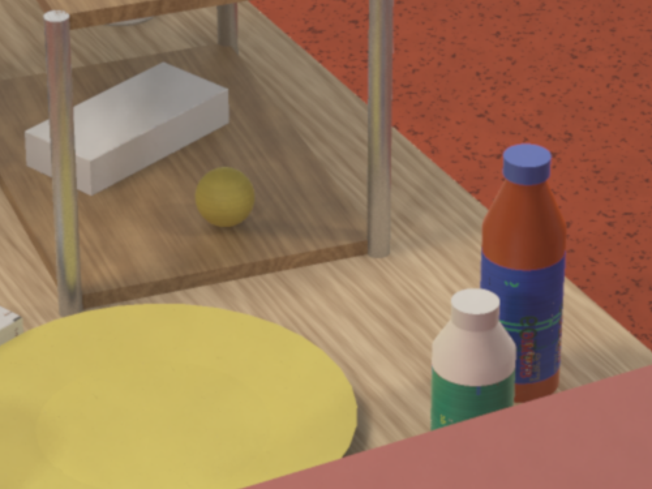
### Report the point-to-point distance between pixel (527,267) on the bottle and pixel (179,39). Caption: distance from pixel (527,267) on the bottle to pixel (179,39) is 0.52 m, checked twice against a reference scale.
0.52 m

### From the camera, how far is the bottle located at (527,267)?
1.68 m

